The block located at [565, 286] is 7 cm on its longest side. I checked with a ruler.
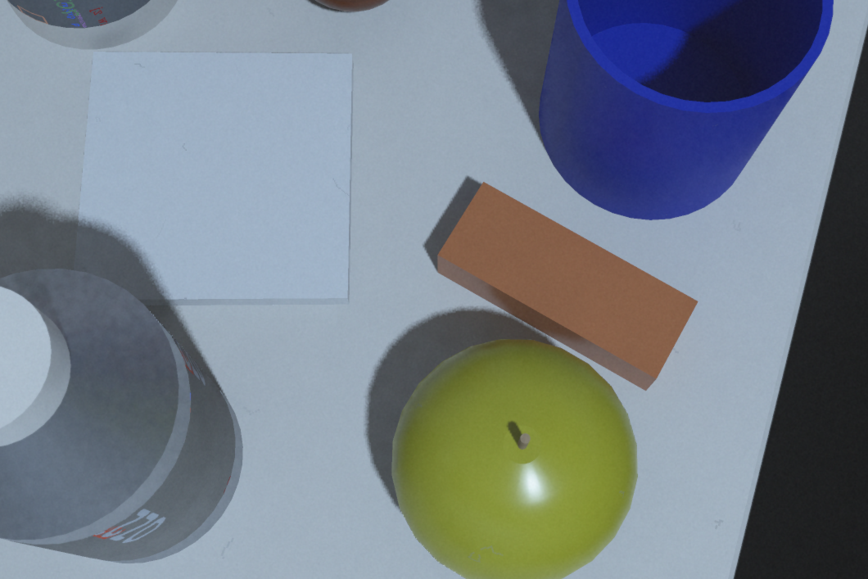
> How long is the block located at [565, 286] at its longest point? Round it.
7 cm
